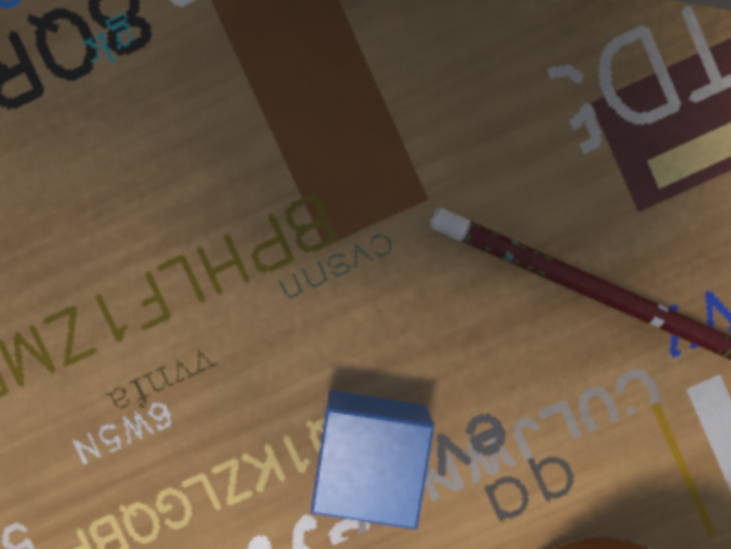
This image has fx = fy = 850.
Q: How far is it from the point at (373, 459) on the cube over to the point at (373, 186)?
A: Around 92 millimeters, point to point.
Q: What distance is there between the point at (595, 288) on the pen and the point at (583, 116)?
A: Around 58 millimeters.
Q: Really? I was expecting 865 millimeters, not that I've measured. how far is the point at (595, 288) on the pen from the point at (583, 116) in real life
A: It's about 58 millimeters.
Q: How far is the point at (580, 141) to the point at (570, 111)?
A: Approximately 11 millimeters.
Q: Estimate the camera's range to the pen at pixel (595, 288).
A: The depth is 285 millimeters.
